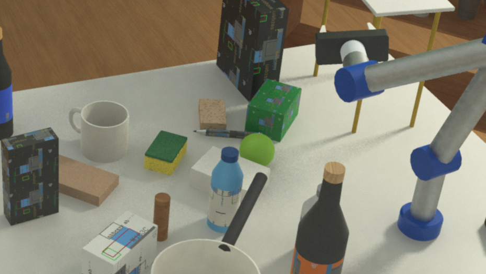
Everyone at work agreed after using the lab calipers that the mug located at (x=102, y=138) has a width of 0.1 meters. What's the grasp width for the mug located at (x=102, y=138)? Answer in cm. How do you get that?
Physical span = 10.0 cm (given)
No estimate is needed, so the answer is 10.0 cm.
